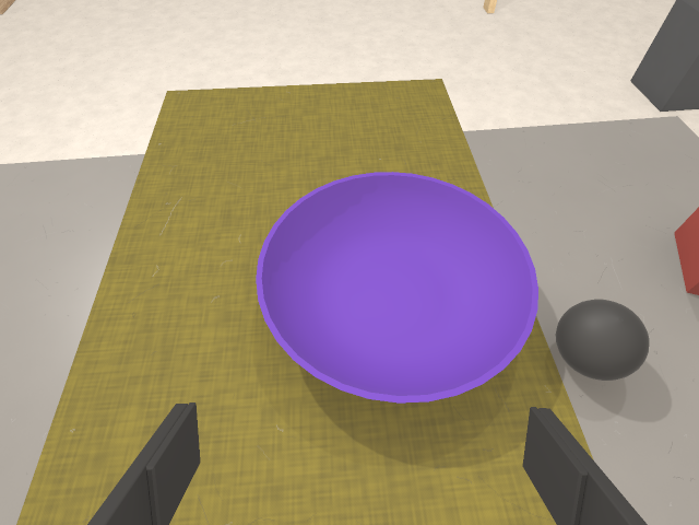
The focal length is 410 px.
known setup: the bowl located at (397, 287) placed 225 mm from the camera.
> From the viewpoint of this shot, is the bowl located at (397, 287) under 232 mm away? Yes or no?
Yes
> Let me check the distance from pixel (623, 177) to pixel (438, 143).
About 128 mm
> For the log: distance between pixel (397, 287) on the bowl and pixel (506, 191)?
About 112 mm
